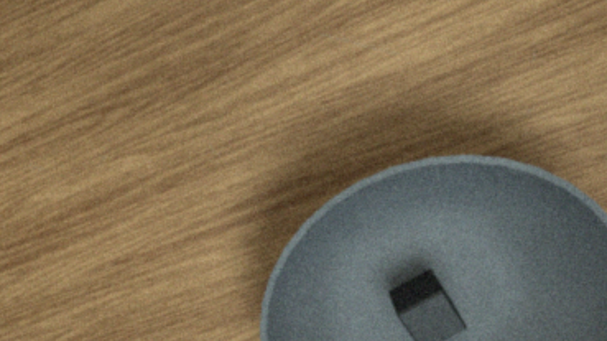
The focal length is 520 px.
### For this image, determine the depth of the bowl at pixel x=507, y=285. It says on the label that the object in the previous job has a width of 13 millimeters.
~271 millimeters.

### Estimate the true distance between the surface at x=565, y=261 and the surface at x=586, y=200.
~45 millimeters.

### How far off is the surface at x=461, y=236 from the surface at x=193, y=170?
~136 millimeters.

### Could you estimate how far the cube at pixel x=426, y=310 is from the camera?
~247 millimeters.

